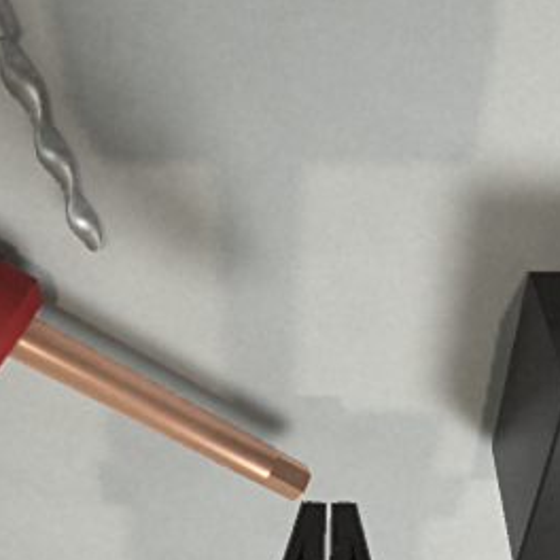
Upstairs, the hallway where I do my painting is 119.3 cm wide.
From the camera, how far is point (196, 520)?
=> 17.4 cm
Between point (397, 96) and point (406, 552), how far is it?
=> 12.9 cm
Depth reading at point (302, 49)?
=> 9.8 cm
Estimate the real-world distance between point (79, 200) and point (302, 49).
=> 4.6 cm
